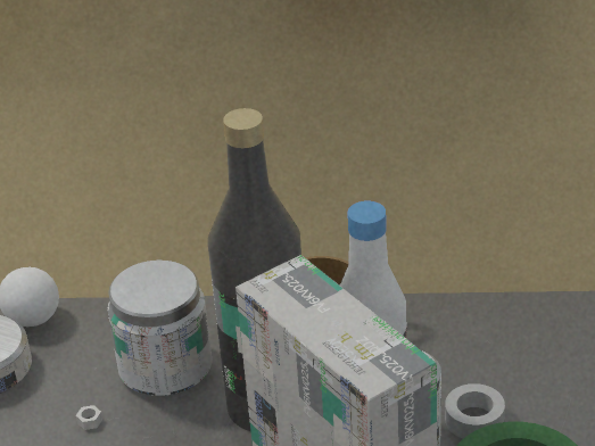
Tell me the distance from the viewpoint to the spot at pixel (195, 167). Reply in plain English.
Approximately 1675 mm.
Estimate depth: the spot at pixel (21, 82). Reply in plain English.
About 1620 mm.
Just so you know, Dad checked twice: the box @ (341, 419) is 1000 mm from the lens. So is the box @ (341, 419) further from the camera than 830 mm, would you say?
yes
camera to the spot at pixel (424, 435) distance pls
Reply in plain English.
The depth is 1012 mm.
